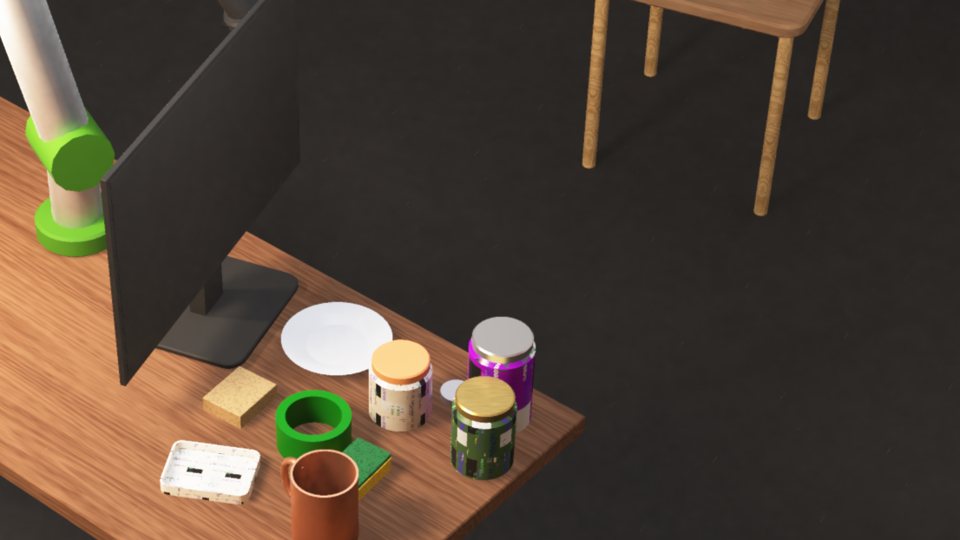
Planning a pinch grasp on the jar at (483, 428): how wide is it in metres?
0.08 m

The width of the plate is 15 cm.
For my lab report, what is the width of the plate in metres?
0.15 m

